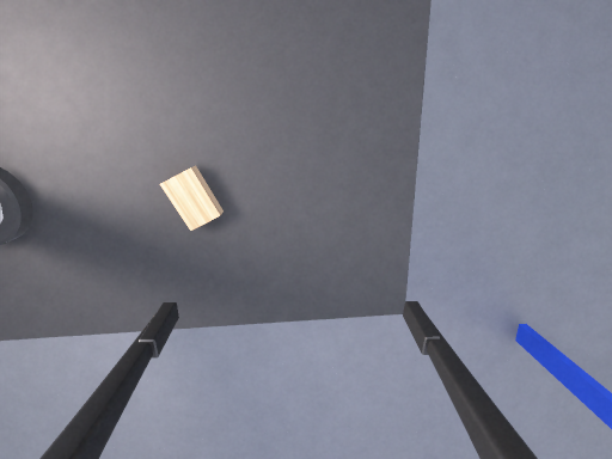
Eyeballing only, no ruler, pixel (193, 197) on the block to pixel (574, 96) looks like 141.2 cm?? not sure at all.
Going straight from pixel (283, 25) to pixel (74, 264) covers 35.3 cm.
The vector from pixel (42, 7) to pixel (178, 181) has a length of 19.3 cm.
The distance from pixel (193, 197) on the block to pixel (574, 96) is 130.9 cm.
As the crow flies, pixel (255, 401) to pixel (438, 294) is 89.6 cm.
